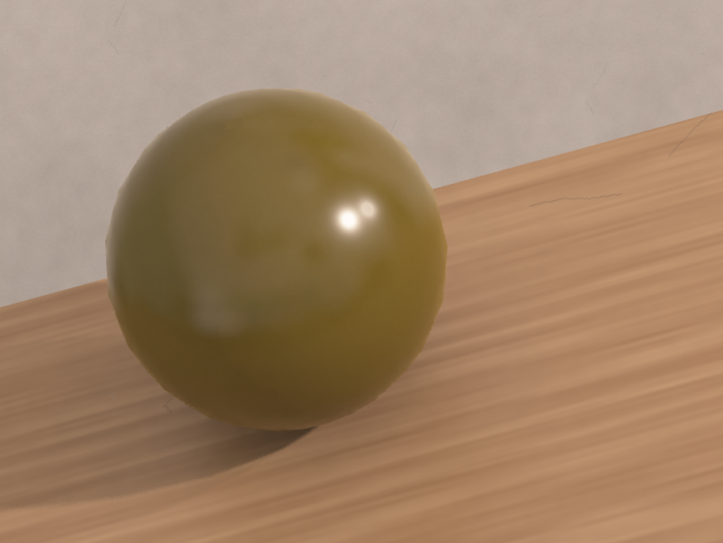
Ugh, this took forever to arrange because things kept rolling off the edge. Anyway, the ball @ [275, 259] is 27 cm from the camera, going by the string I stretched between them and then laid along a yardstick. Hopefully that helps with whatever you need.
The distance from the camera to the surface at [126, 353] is 31.7 cm.
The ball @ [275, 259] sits 27 cm from the camera.
